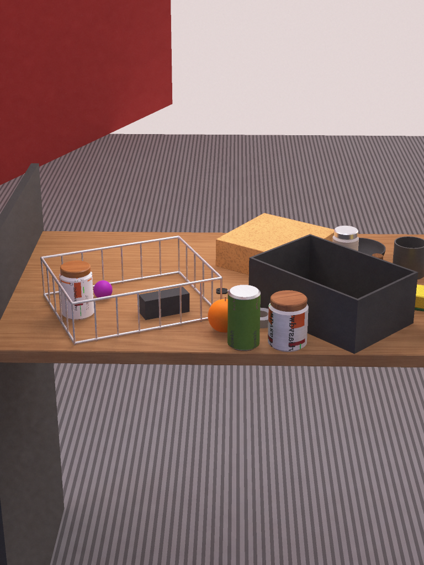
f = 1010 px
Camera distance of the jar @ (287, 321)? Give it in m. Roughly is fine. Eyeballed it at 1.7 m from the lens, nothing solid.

2 m

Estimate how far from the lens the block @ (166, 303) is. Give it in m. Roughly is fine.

2.2 m

